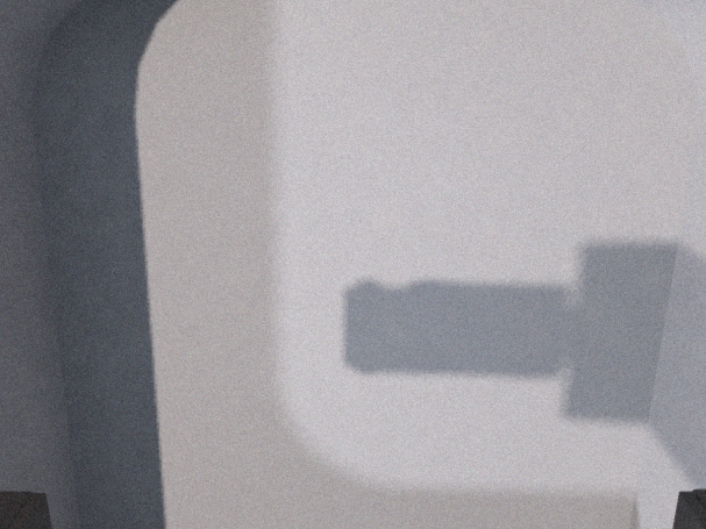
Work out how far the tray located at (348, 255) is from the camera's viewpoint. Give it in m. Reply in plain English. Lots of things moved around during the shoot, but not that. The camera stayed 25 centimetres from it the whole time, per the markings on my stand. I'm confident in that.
It's 0.25 metres, as stated.
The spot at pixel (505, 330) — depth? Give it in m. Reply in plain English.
The depth is 0.259 metres.
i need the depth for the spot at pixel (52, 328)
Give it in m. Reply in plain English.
0.256 metres.
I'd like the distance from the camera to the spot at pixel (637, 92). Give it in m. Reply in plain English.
It's 0.232 metres away.
